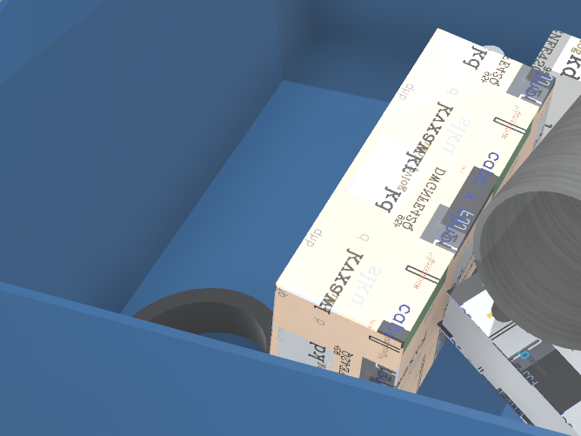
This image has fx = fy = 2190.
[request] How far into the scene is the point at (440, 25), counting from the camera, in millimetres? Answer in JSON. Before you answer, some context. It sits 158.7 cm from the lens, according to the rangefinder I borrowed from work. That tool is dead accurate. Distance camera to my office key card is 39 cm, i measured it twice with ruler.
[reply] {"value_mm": 1587}
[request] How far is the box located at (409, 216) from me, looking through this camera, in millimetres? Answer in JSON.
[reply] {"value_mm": 1196}
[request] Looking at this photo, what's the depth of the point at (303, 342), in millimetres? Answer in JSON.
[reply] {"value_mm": 1194}
